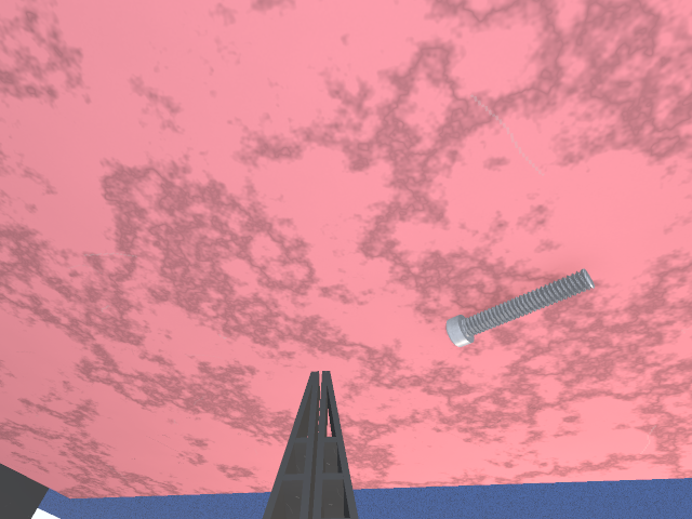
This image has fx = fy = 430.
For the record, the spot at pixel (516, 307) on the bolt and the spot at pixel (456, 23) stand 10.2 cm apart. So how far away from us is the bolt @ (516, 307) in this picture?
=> approx. 16.3 cm
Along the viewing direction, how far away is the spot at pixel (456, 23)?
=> approx. 10.9 cm
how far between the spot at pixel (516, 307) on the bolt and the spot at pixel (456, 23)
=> 10.2 cm
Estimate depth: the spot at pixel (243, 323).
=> approx. 20.4 cm
